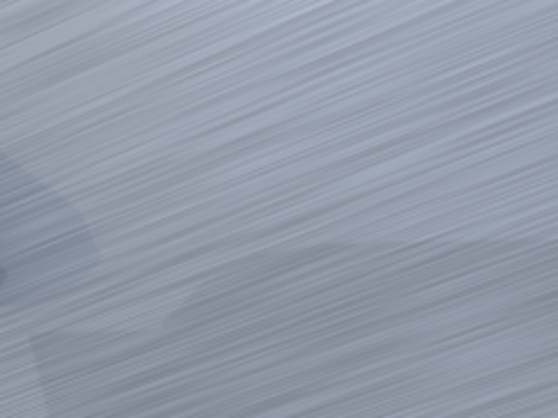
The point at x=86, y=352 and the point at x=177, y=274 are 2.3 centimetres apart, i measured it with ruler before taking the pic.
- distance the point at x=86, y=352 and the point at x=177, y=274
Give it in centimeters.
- 2.3 centimetres
